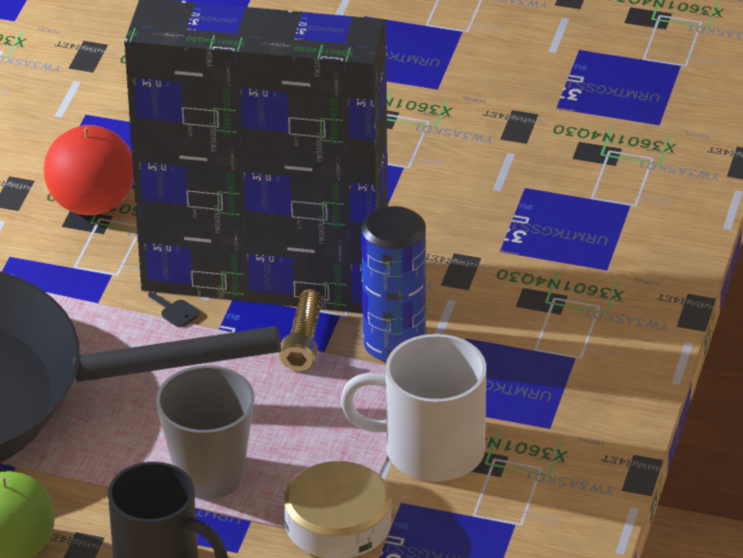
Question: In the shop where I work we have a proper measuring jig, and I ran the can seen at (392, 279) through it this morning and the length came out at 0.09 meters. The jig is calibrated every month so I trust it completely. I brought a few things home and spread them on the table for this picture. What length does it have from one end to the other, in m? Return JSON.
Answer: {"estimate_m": 0.09}

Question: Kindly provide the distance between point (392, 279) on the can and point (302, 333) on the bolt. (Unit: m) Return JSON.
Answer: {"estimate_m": 0.07}

